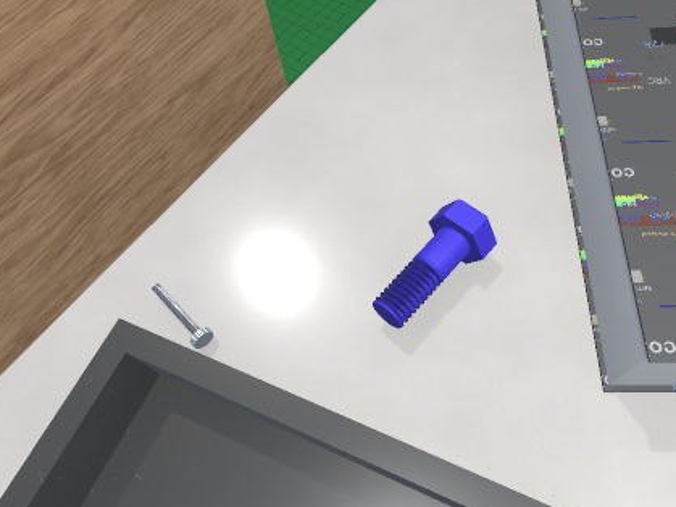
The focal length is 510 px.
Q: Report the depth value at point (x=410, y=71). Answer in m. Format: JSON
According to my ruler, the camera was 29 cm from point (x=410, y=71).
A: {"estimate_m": 0.29}
